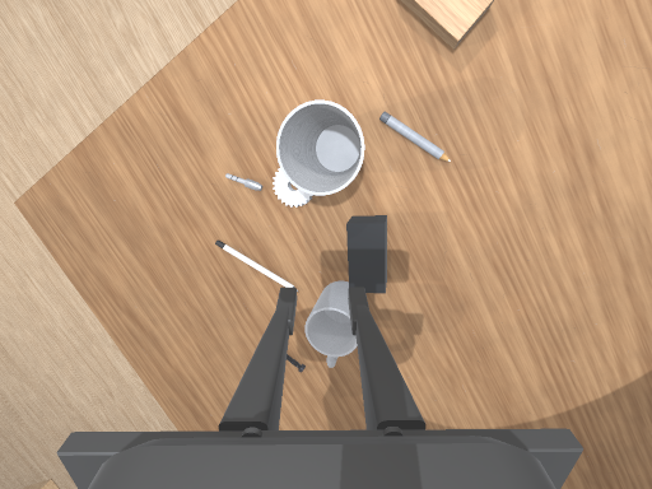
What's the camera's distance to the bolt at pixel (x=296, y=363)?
About 481 millimetres
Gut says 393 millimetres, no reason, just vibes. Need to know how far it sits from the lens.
About 481 millimetres
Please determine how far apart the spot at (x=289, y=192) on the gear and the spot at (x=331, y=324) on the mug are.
About 189 millimetres
